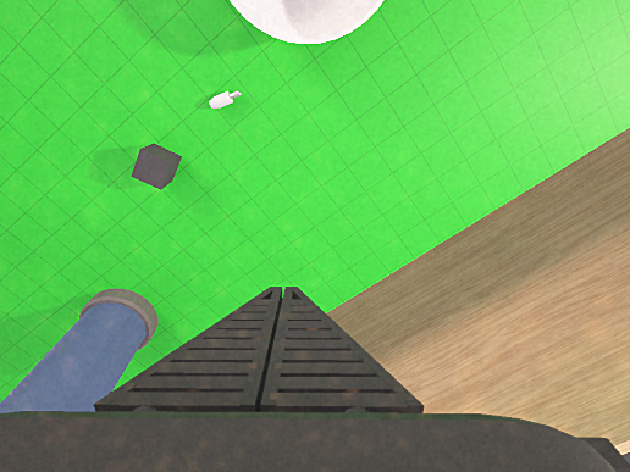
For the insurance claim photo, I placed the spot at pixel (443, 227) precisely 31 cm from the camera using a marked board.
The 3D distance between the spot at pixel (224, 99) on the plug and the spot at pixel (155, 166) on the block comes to 8 cm.
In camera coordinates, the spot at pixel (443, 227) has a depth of 31 cm.
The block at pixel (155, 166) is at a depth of 25 cm.
